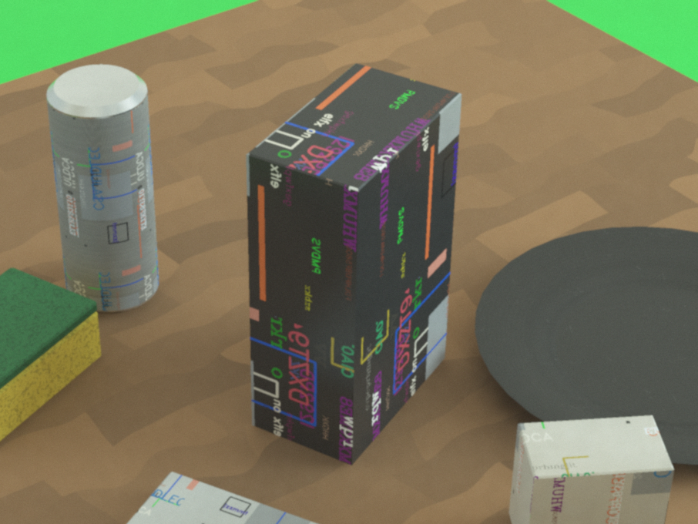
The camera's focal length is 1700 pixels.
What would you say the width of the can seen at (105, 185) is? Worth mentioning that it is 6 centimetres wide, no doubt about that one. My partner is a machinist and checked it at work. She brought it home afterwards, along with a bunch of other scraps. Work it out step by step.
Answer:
Actual span ≈ 6.0 cm, as given
Answer: 6.0 cm
